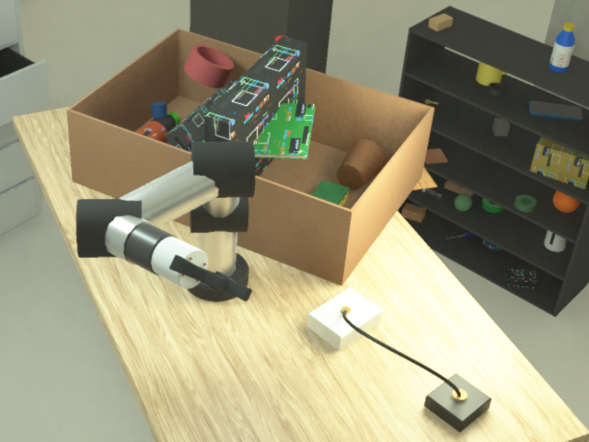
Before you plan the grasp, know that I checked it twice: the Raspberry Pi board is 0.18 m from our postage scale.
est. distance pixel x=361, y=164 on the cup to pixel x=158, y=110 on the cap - 0.45 m
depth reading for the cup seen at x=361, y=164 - 2.01 m
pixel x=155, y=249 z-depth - 1.42 m
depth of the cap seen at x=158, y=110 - 2.11 m
